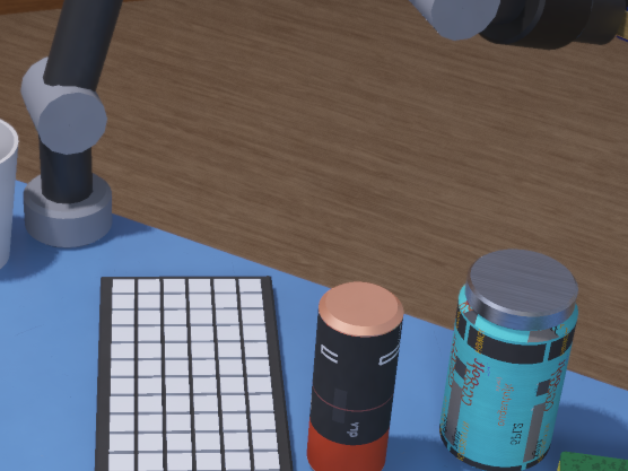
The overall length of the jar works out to 5.9 inches.
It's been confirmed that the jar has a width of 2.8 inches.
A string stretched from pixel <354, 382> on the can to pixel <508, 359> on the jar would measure 3.7 inches.
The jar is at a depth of 36.8 inches.
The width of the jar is 2.8 inches.
